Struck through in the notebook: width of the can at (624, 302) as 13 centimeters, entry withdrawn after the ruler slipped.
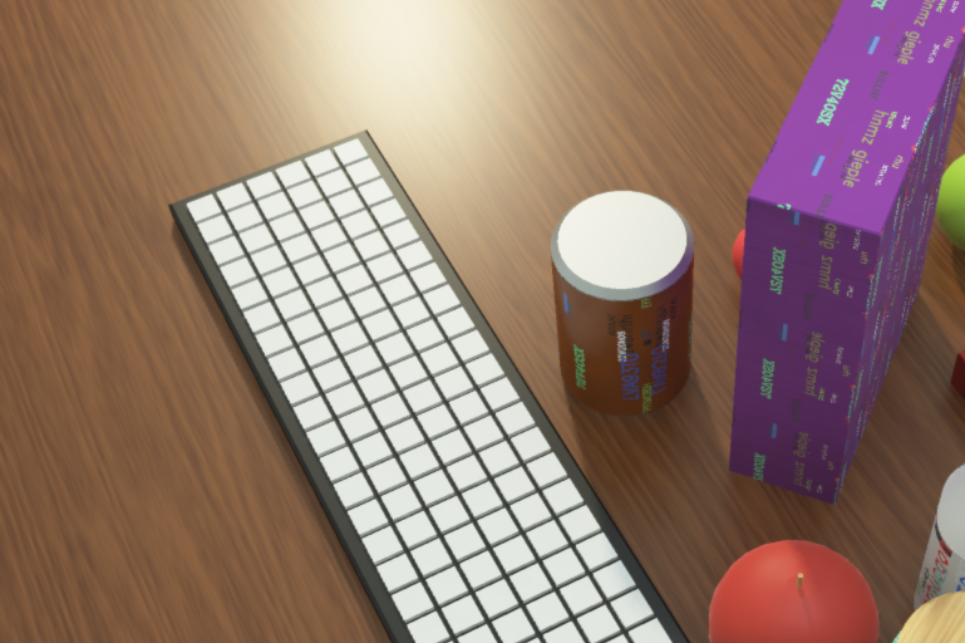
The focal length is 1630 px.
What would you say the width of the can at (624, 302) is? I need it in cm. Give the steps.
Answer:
Distance ≈ 84.9 cm
Edges: (555, 303), (692, 303)
Span in the image = 692 - 555 = 137 px
Real span = distance · span in the image / focal length = 84.9 · 137 / 1630 = 7.1 cm
